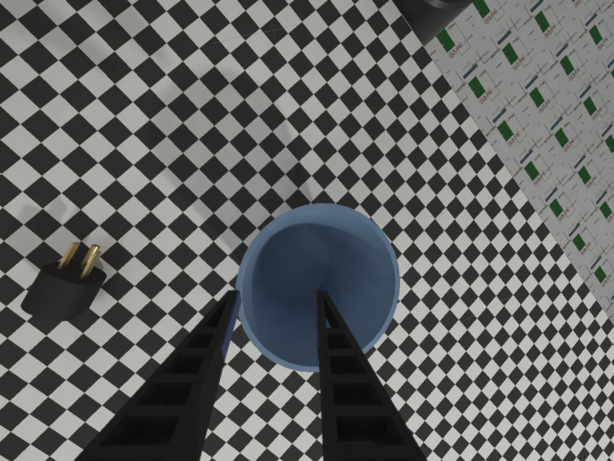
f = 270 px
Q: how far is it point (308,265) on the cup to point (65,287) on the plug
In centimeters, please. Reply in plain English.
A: Somewhere around 15.2 centimeters.
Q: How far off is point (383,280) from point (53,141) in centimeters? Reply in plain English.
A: I'd say 22.9 centimeters.
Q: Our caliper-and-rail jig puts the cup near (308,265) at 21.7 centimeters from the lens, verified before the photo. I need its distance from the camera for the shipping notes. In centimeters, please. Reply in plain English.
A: It's 21.7 centimeters away.
